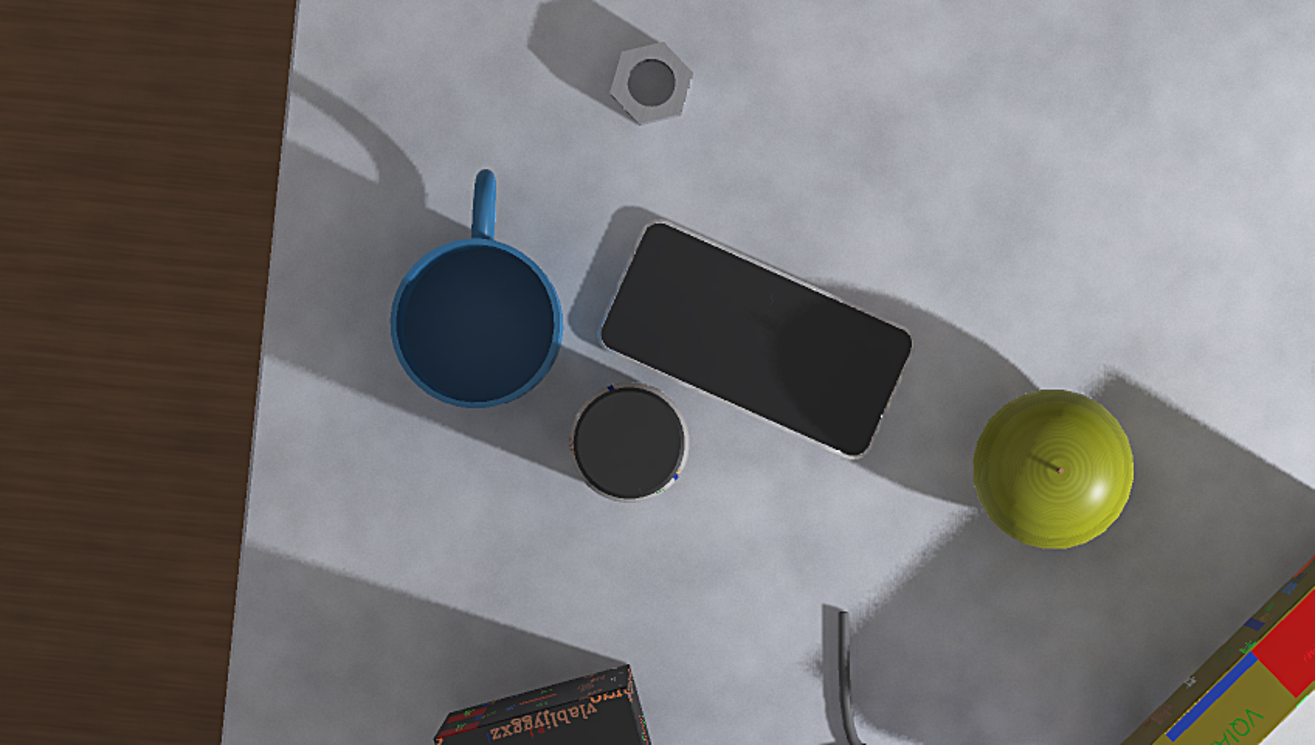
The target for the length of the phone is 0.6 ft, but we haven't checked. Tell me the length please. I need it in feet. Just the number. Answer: 0.5
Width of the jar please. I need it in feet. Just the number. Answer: 0.2
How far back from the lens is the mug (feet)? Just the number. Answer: 7.8
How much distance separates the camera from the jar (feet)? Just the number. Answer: 7.4
